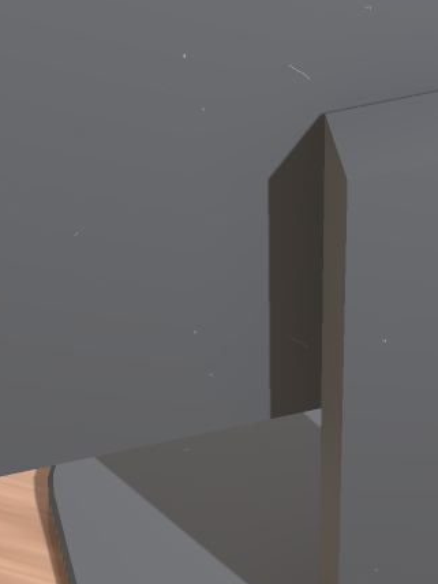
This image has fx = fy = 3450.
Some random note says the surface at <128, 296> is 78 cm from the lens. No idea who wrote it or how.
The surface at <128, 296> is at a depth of 104 cm.
